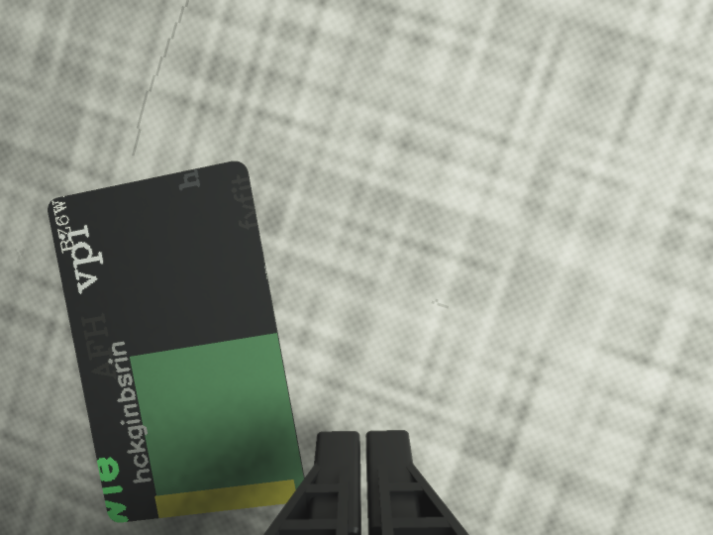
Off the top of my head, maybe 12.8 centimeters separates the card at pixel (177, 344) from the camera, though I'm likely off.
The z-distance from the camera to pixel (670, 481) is 10.6 centimeters.
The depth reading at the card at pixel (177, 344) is 11.7 centimeters.
